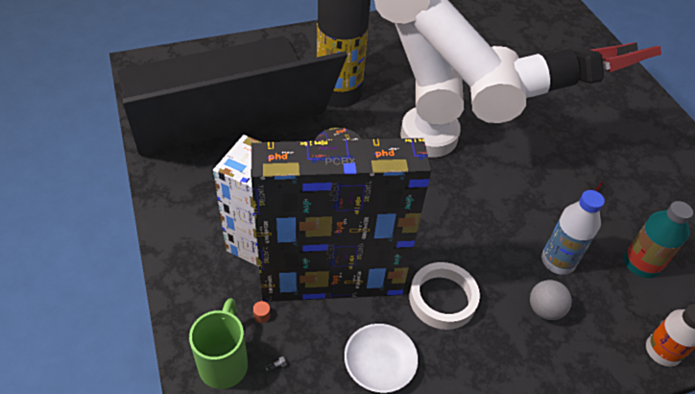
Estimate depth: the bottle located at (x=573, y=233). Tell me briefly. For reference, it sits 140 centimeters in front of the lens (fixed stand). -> 140 centimeters, as you mentioned.
